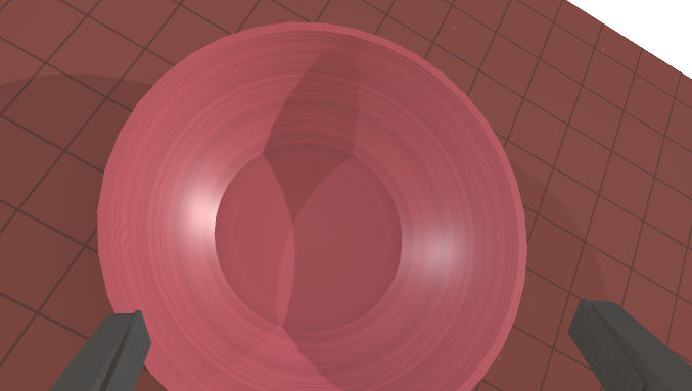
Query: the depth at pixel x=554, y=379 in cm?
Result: 18.1 cm
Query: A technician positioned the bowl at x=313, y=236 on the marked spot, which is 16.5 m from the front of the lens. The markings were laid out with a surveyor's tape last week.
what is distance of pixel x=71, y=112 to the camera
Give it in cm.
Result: 15.7 cm
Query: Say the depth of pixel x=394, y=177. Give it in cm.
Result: 17.8 cm
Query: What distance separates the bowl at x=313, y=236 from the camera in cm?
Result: About 16.5 cm, going by the photo. Is 16.5 m a typo?
